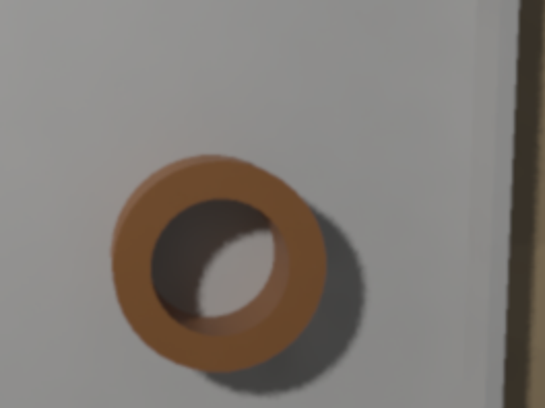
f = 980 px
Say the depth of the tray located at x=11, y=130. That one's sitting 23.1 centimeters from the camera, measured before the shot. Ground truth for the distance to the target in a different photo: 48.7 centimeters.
23.1 centimeters

